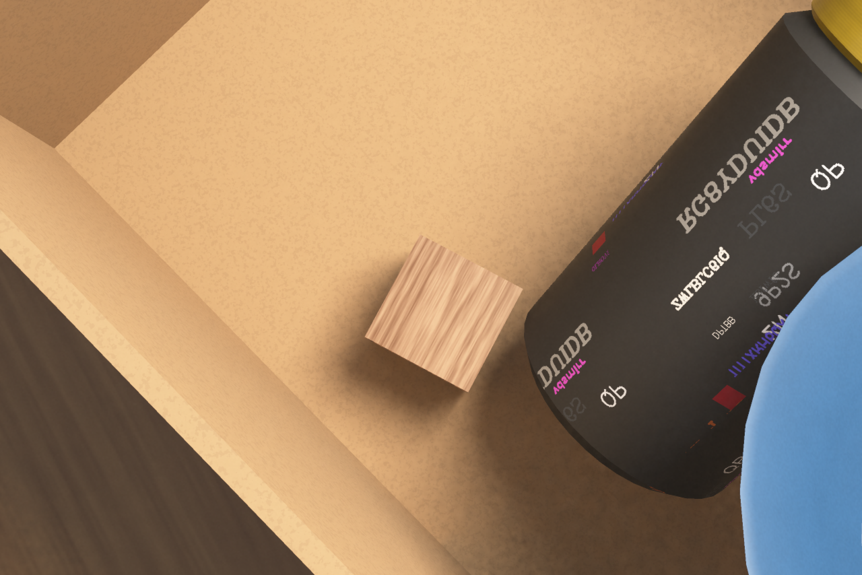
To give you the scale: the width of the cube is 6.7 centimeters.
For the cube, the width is 6.7 centimeters.
